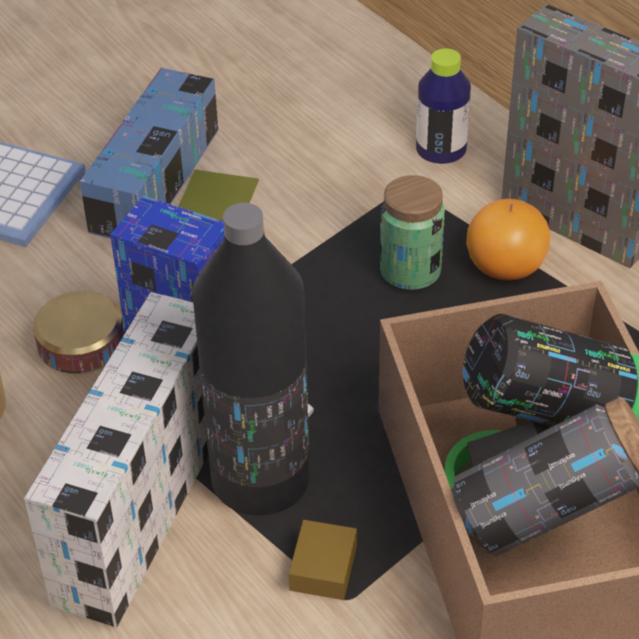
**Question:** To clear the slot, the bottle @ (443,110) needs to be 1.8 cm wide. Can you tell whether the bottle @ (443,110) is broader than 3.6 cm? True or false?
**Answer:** True

